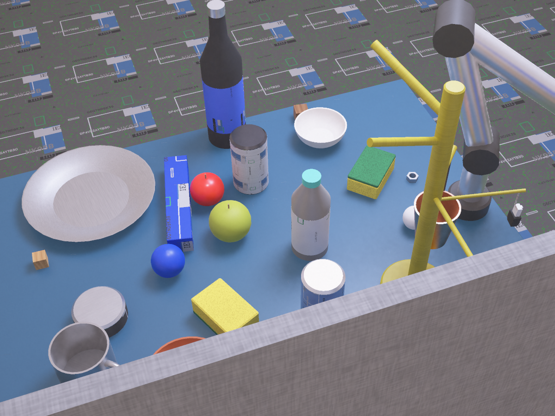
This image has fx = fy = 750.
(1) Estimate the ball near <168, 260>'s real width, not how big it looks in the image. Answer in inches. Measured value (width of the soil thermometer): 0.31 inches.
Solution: 2.2 inches
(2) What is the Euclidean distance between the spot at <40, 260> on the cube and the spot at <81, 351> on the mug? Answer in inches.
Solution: 7.6 inches
